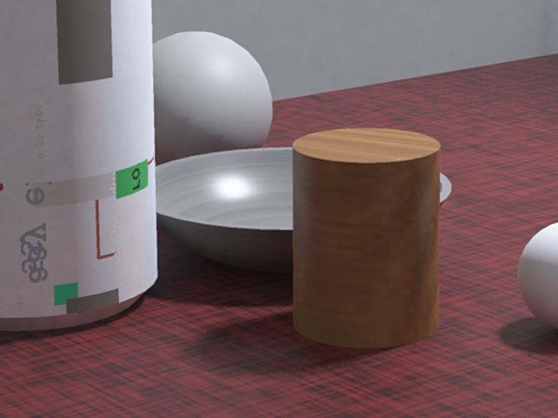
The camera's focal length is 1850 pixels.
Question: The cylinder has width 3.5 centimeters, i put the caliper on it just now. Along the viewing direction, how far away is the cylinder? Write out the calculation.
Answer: True span = 3.5 cm, as given
Endpoints: (293, 238), (438, 238)
Apparent span = 438 − 293 = 145 px
Depth = focal length × true span ÷ apparent span = 1850 × 3.5 ÷ 145 = 44.7 cm
